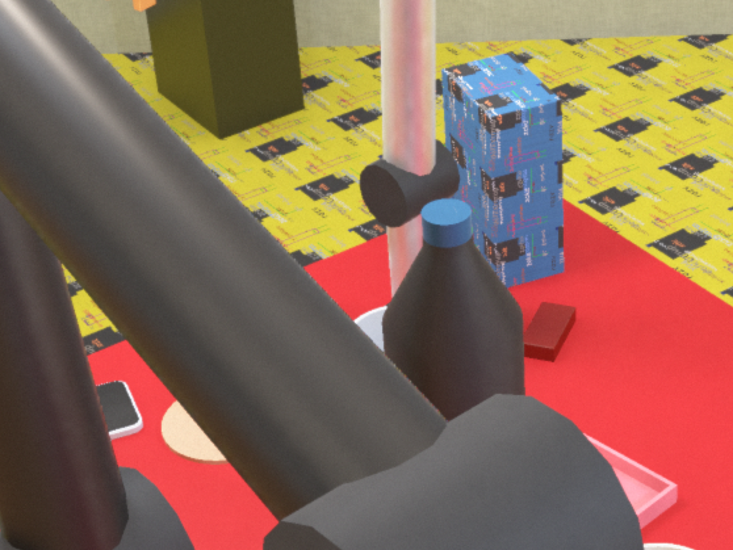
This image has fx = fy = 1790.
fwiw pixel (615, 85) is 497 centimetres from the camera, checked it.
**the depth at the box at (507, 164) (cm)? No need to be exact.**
193 centimetres.

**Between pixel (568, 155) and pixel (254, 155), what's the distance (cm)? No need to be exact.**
84 centimetres.

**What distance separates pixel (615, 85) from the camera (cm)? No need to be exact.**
497 centimetres.

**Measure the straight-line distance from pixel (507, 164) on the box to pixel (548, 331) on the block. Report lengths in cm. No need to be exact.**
19 centimetres.

